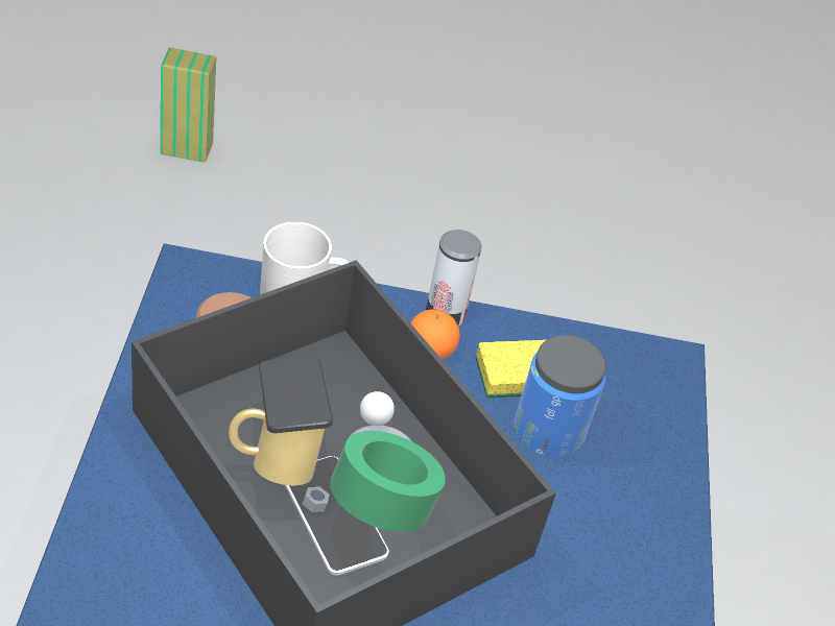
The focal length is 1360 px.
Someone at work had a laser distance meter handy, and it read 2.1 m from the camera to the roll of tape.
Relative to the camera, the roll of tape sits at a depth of 2.1 m.
